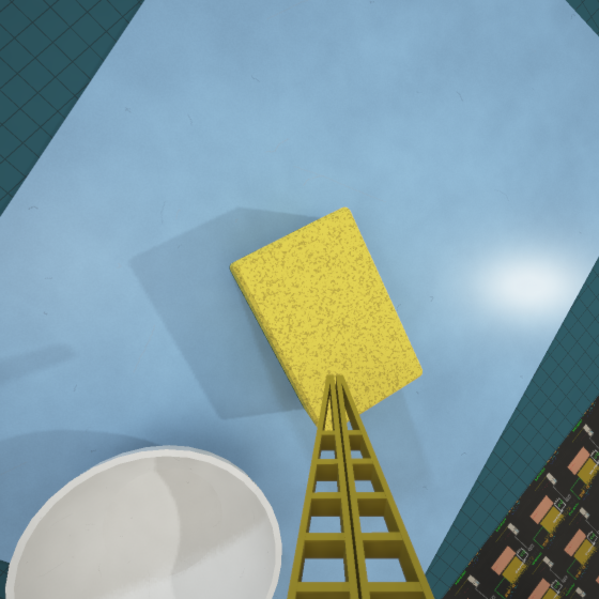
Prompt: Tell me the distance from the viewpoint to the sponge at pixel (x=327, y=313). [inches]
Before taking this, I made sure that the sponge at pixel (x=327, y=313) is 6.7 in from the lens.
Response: That's 6.7 in.

